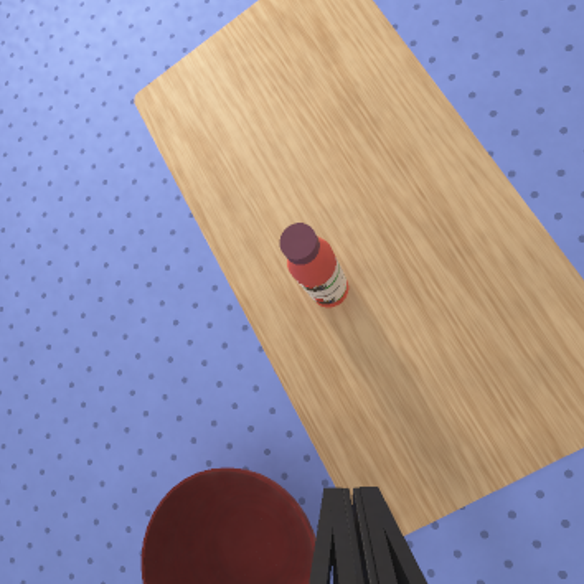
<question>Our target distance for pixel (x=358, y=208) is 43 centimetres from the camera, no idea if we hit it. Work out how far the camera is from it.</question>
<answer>47.8 centimetres</answer>
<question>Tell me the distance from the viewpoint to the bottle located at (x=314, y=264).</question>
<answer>35.1 centimetres</answer>
